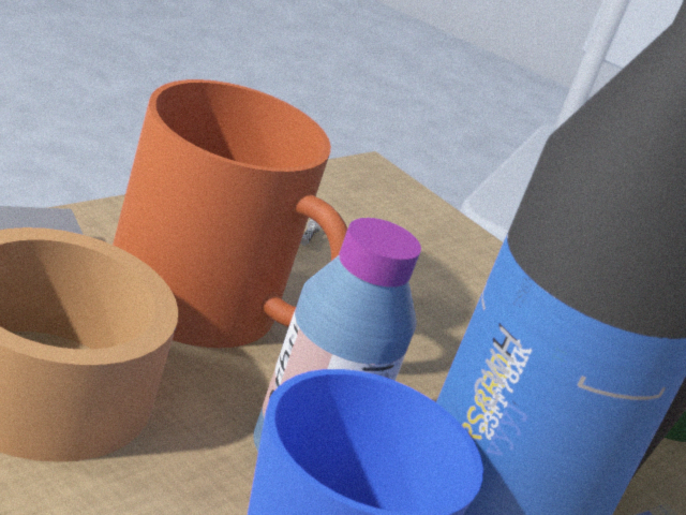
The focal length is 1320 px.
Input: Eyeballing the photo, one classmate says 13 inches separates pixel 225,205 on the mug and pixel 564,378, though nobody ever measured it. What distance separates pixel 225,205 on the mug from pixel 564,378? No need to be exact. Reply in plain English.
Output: The Euclidean distance from pixel 225,205 on the mug to pixel 564,378 measures 8 inches.
